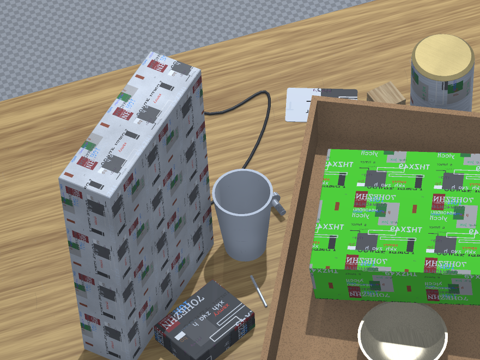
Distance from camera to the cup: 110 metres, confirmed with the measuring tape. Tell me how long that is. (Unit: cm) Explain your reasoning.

110 metres can't be right, so I'll go by the picture.
Distance from the camera ≈ 270.7 cm
Endpoints: (242, 169), (242, 261)
Span in the image = 261 - 169 = 92 px
Focal length ≈ 2380 px
Real span = distance from the camera × span in the image / focal length = 270.7 × 92 / 2380 = 10.5 cm
